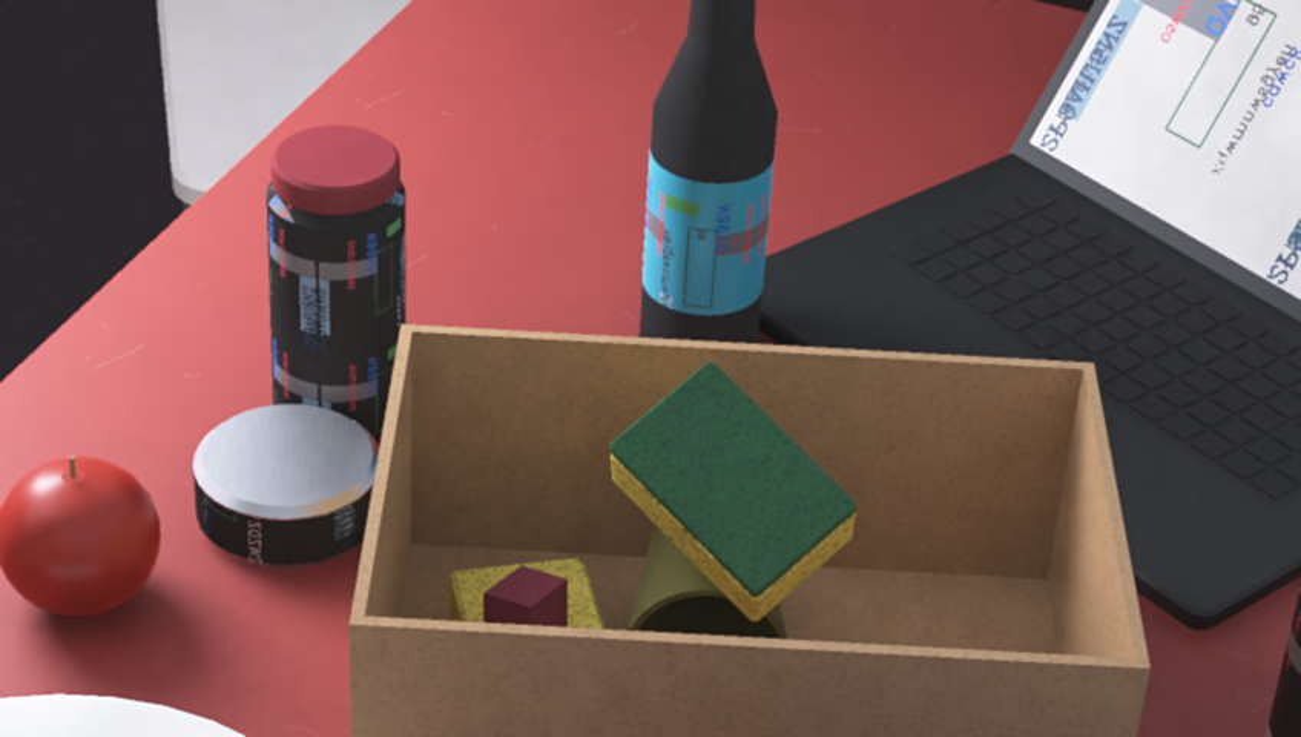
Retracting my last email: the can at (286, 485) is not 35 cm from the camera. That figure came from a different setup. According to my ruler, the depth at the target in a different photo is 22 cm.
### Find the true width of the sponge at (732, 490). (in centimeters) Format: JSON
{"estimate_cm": 6.3}

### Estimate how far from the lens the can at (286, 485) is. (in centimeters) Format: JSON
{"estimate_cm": 124.9}

